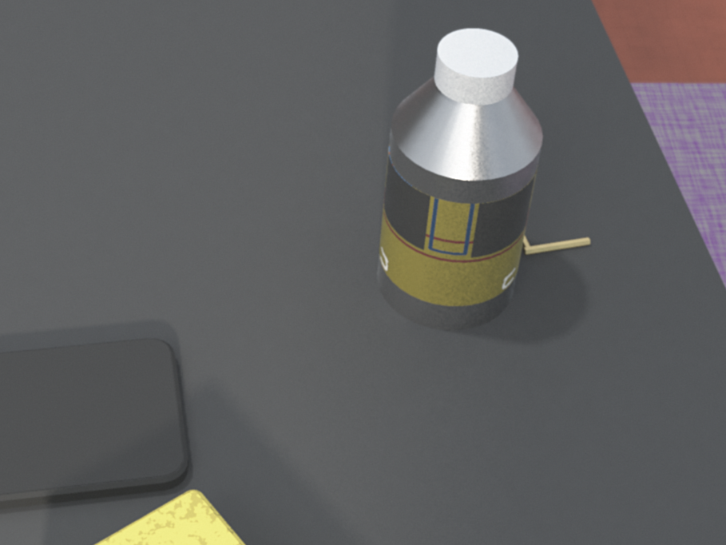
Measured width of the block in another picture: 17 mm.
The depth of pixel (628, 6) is 1864 mm.
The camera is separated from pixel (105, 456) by 534 mm.
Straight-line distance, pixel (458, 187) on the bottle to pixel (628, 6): 1393 mm.
